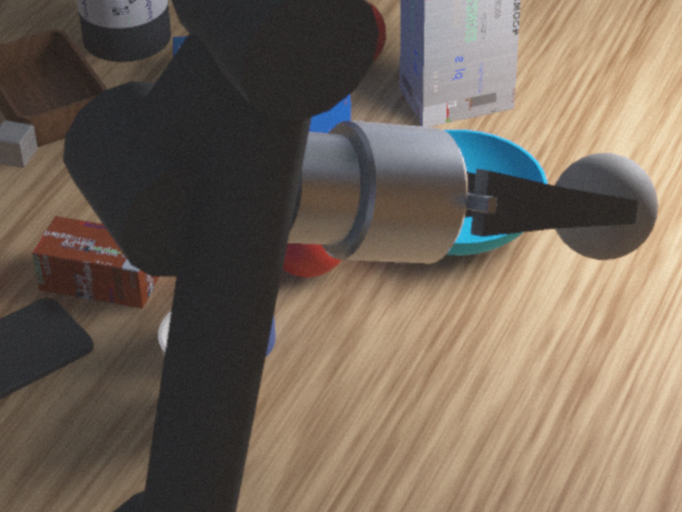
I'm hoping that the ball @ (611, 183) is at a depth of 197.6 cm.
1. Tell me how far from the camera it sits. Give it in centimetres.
103.2 centimetres.
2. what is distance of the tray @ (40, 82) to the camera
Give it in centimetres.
164.5 centimetres.
